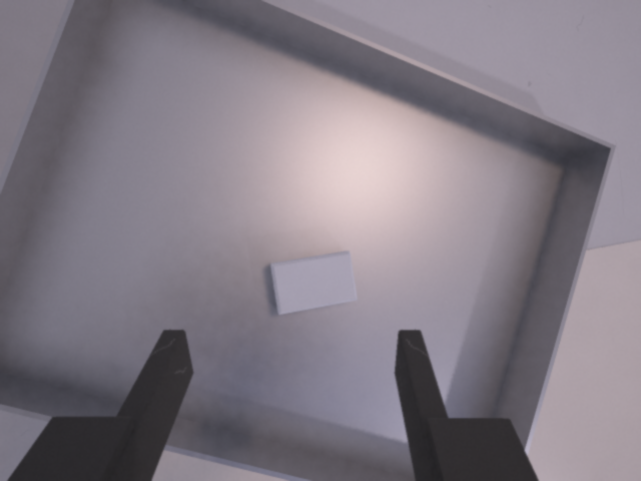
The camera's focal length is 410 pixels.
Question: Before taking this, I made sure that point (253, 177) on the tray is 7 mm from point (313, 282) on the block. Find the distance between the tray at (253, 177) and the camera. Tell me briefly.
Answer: The depth is 24.3cm.

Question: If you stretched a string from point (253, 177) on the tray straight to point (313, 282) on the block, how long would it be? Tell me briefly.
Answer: That 7 mm doesn't fit this picture. I'd estimate 7cm.

